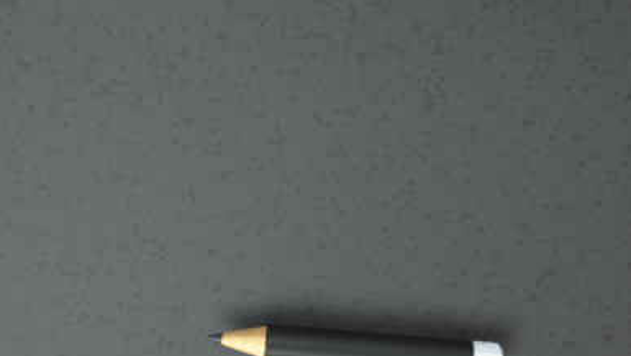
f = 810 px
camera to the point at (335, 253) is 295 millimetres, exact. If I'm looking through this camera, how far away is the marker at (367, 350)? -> 293 millimetres
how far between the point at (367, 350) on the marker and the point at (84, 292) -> 106 millimetres
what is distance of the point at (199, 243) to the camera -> 293 millimetres
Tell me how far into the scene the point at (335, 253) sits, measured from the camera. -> 295 millimetres
